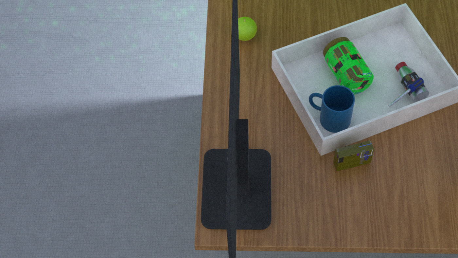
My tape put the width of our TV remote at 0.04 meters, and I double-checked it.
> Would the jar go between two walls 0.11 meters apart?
Yes.
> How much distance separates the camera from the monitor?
1.77 meters.
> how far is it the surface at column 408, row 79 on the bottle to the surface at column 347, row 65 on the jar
0.16 meters.
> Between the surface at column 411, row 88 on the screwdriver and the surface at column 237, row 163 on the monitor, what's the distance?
0.54 meters.
